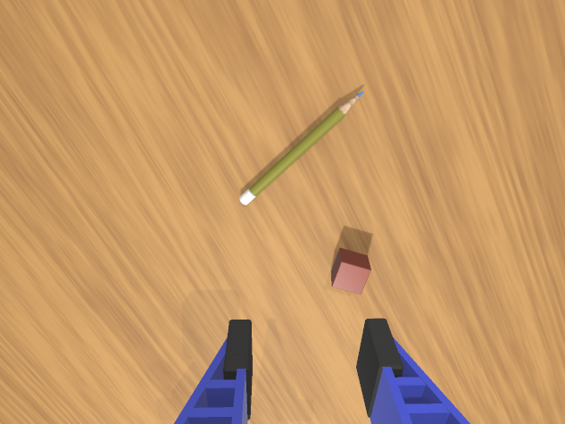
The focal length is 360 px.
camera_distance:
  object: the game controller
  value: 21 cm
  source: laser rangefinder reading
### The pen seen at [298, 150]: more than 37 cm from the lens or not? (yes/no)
No.

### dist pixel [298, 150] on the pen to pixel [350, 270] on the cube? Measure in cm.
approx 9 cm

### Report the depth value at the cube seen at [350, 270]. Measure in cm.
Maybe 26 cm.

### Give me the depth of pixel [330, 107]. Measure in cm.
About 25 cm from the camera.

